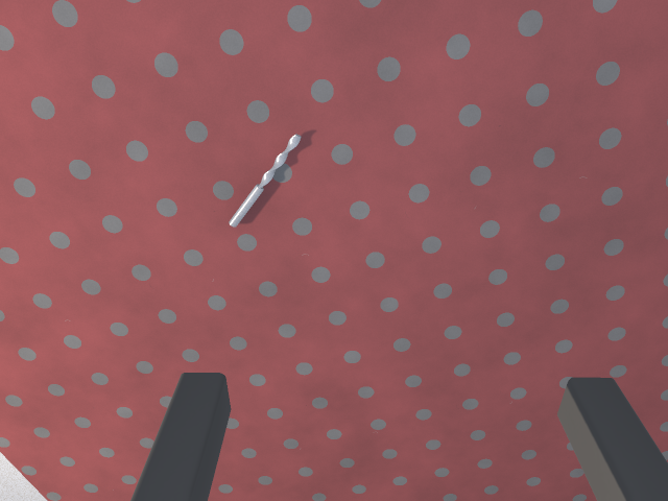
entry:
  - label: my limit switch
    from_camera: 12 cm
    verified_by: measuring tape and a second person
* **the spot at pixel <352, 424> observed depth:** 42.7 cm
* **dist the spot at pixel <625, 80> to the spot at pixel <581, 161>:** 5.1 cm
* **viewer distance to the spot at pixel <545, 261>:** 34.8 cm
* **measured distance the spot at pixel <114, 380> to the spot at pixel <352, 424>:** 20.3 cm
